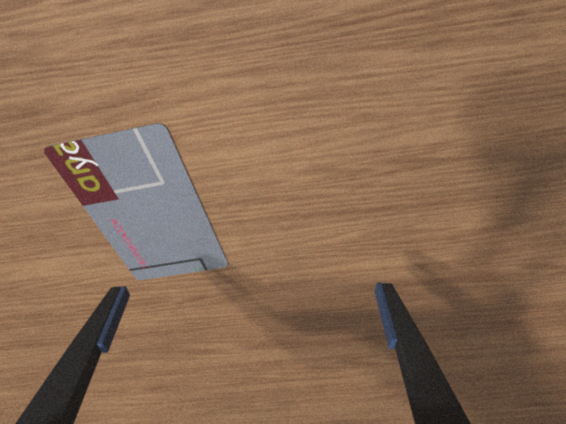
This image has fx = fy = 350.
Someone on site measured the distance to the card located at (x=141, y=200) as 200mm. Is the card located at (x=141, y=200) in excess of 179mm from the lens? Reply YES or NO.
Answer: YES
